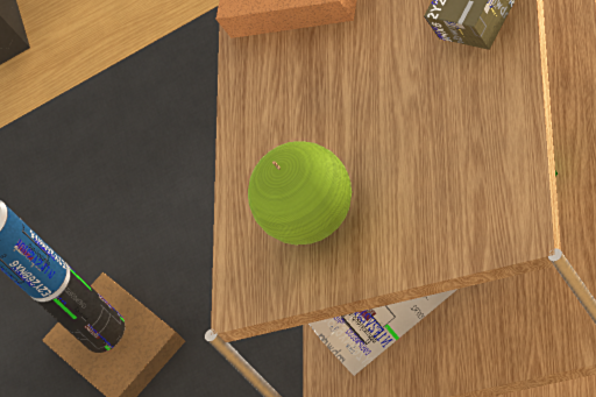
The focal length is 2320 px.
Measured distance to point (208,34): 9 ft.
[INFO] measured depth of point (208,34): 9 ft
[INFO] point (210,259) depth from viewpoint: 8 ft
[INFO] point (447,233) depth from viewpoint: 6 ft
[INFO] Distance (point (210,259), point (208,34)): 1 ft
